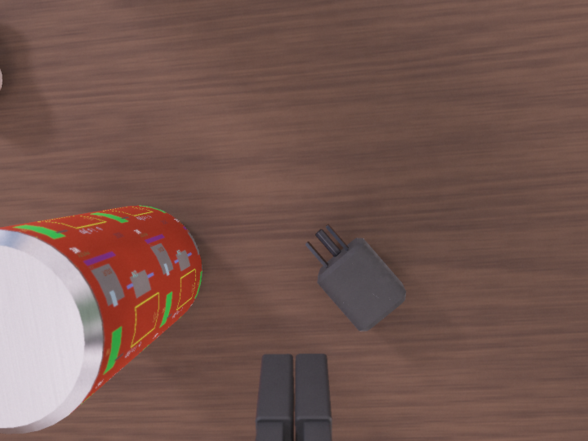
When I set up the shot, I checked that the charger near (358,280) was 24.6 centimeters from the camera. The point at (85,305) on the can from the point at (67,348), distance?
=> 1.4 centimeters
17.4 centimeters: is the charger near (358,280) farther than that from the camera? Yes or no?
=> Yes
